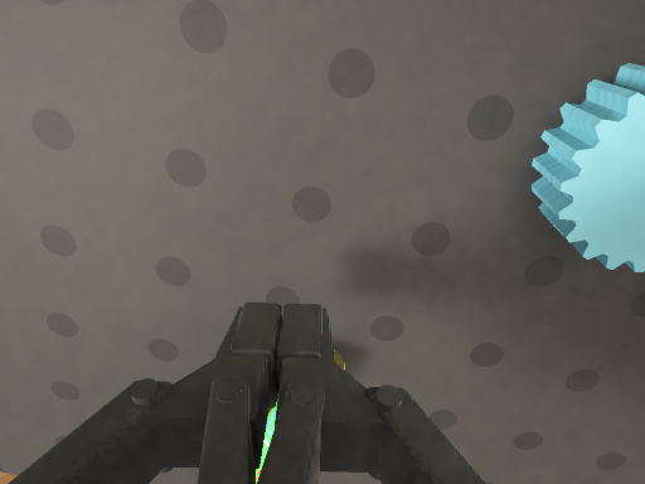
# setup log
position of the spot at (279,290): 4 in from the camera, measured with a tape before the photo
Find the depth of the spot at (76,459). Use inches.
About 1.9 in
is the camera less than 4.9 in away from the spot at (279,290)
Yes
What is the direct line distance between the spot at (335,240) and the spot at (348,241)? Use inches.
About 0.1 in
